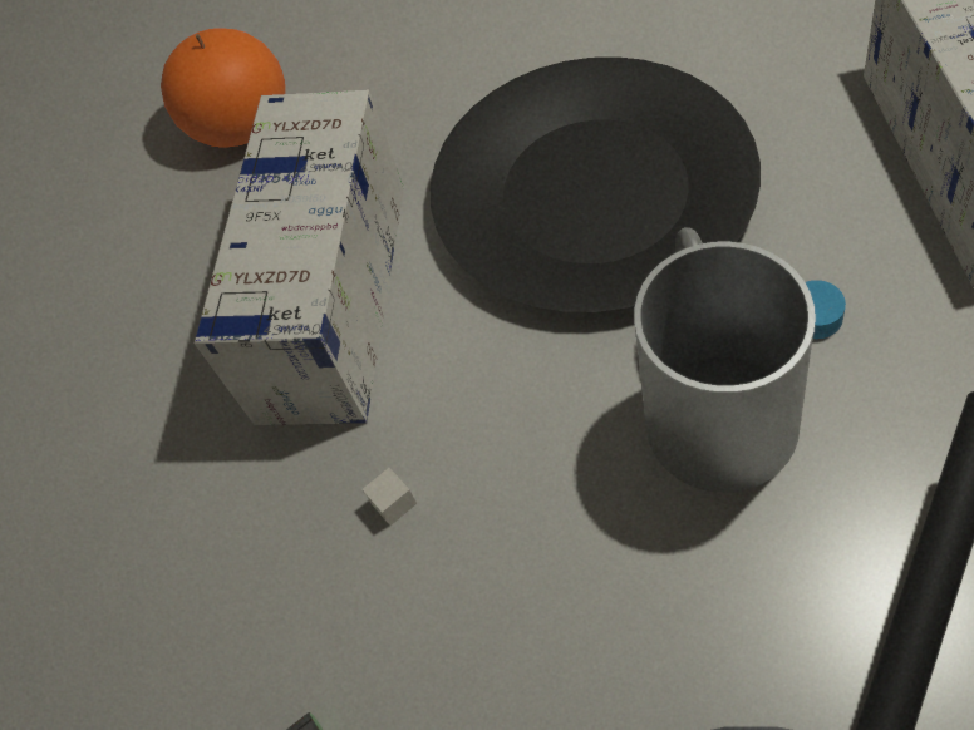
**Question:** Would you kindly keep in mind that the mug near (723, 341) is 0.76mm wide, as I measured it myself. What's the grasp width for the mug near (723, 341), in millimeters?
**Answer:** 0.76mm can't be right. It looks like about 79mm.

